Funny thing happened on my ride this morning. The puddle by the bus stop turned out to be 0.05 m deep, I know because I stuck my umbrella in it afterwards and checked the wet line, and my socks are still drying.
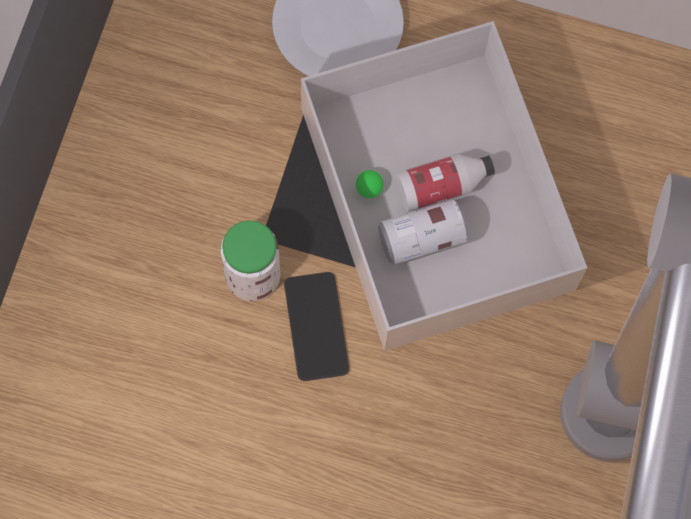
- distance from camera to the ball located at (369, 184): 2.67 m
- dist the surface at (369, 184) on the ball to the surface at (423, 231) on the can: 0.11 m
